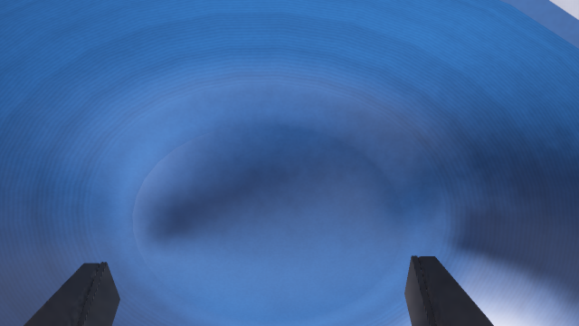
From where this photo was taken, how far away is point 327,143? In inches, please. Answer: 5 inches
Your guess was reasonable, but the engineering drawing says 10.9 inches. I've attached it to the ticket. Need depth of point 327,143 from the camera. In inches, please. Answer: 10.9 inches
